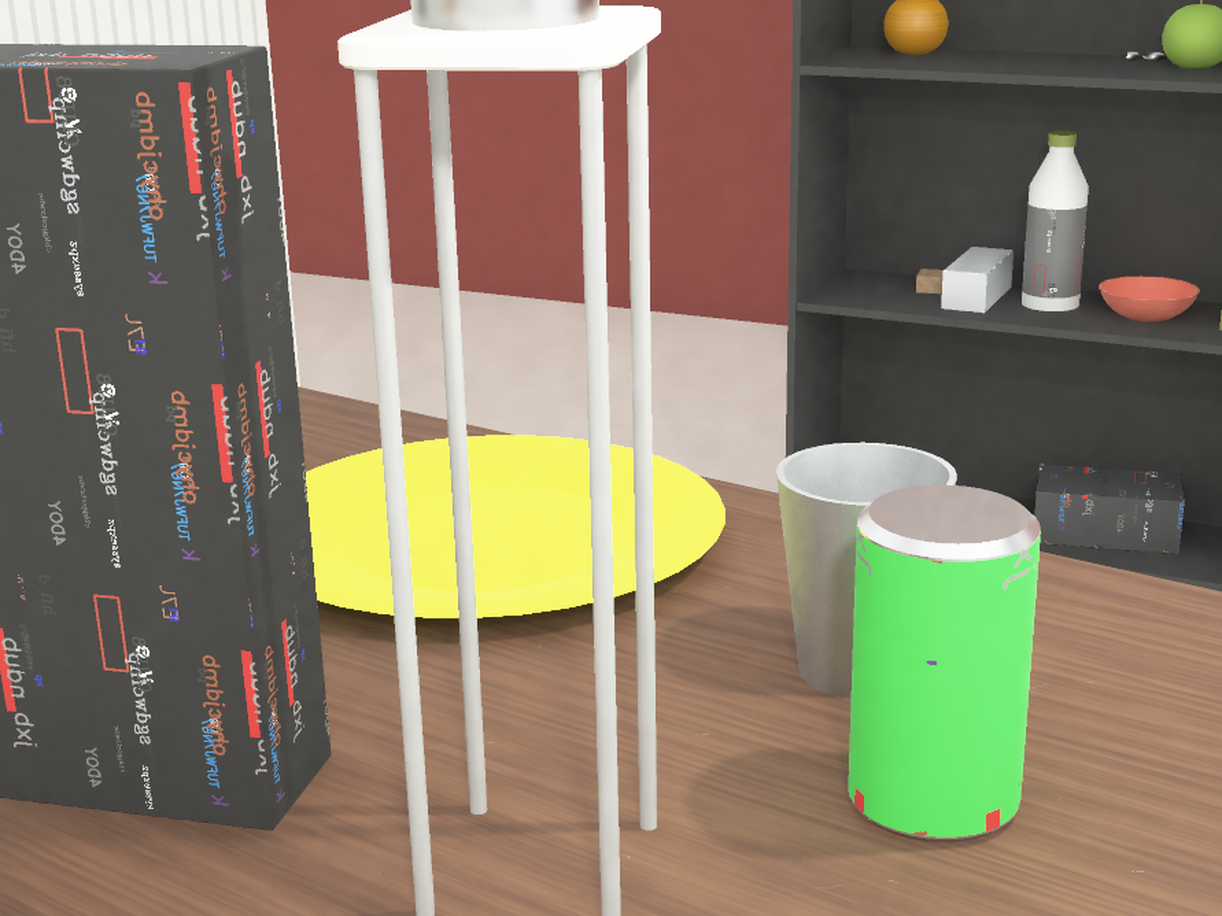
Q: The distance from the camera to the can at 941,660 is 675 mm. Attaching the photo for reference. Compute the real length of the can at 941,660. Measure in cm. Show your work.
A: Depth ~ 67.5 cm (from the question)
Endpoints: (925, 841), (952, 486)
Apparent span = sqrt((952 - 925)**2 + (841 - 486)**2) = 356 px
Focal length ~ 1800 px
True span = depth * apparent span / focal length = 67.5 * 356 / 1800 = 13.3 cm
